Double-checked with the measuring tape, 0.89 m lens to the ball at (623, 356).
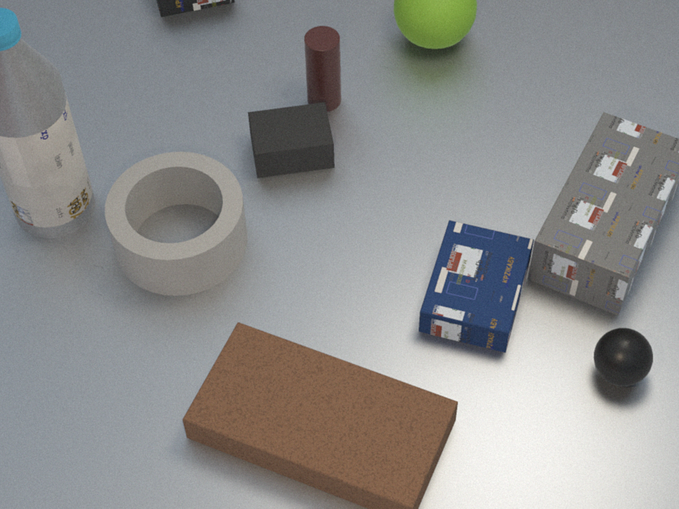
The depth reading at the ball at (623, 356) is 0.89 m.
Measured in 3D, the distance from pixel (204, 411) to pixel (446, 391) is 0.18 m.
